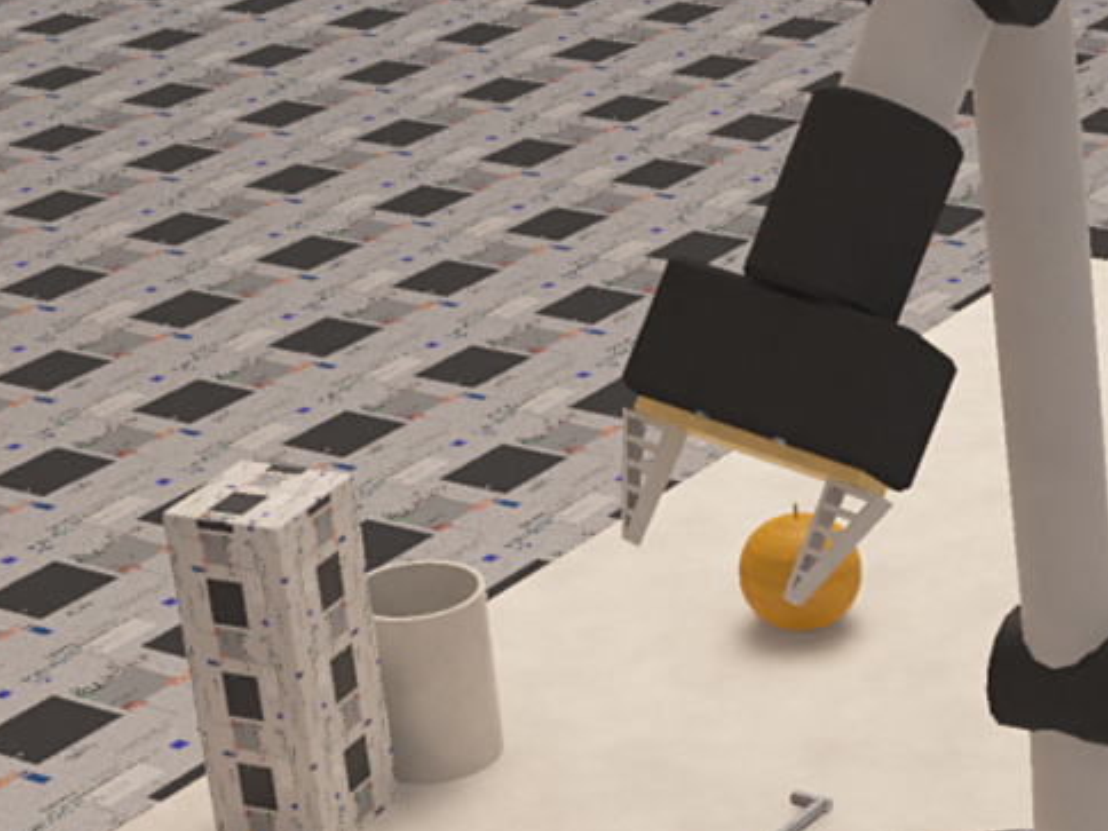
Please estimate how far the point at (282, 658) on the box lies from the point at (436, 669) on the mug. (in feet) 0.4 ft
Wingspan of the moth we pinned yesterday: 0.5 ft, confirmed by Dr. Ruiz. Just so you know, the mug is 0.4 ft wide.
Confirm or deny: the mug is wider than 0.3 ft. yes
